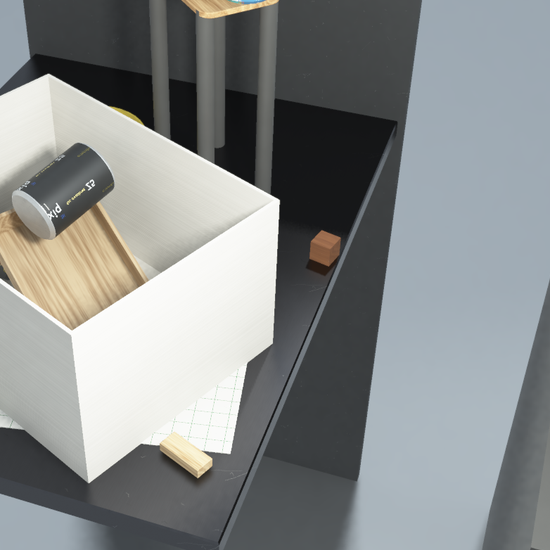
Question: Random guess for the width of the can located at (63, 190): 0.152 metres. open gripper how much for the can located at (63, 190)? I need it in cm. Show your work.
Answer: Distance ≈ 129.4 cm
Opposite edges: (45, 167), (83, 214)
Apparent span = √((83 - 45)² + (214 - 167)²) = 60 px
Focal length ≈ 1070 px
Real span = distance × apparent span / focal length = 129.4 × 60 / 1070 = 7.3 cm
